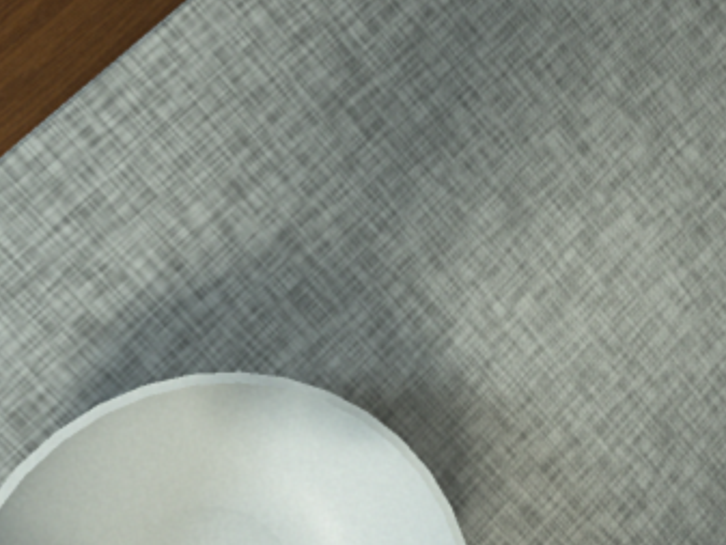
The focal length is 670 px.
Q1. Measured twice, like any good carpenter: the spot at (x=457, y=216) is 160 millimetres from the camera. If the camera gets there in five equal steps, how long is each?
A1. 32 millimetres

